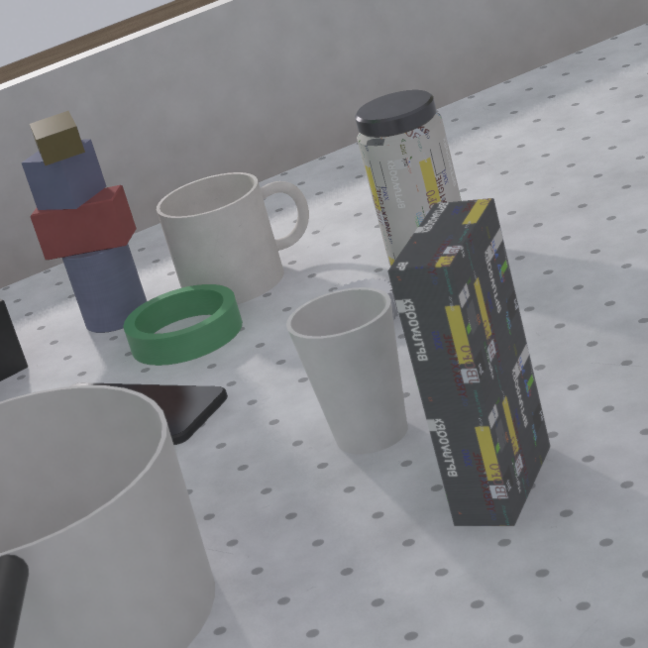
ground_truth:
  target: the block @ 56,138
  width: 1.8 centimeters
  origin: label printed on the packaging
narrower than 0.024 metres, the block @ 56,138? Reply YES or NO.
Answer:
YES
